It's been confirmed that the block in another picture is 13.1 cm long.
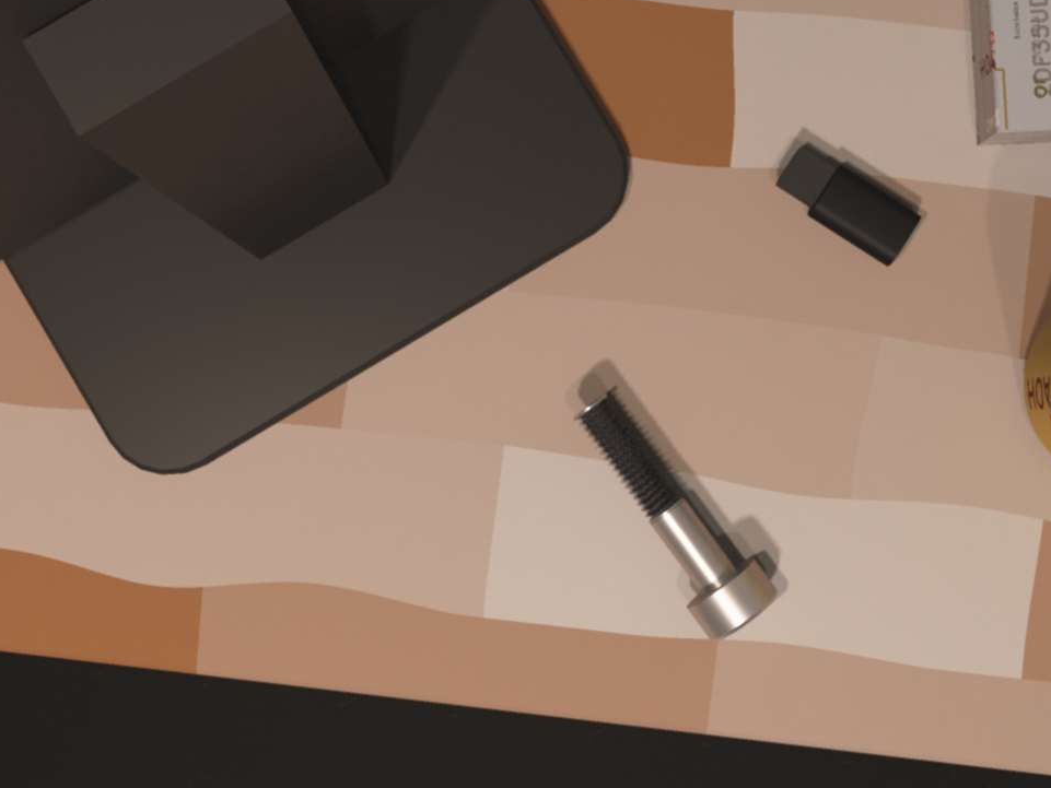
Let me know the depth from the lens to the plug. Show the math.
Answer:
Real size ≈ 5.2 cm
Opposite edges: (786, 166), (905, 242)
Apparent size = sqrt((905 - 786)^2 + (242 - 166)^2) = 141 px
Focal length ≈ 1820 px
Depth = focal length * real size / apparent size = 1820 * 5.2 / 141 = 67.1 cm
